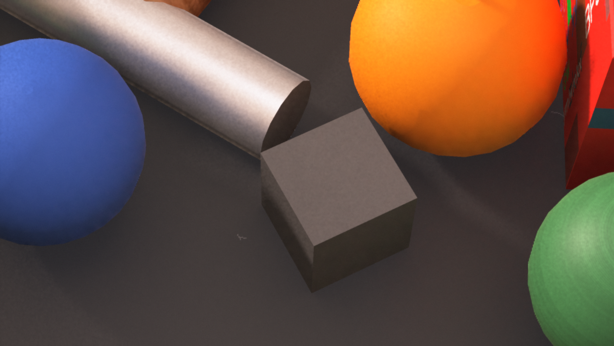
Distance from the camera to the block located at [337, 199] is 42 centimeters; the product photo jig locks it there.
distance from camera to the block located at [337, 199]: 42 centimeters
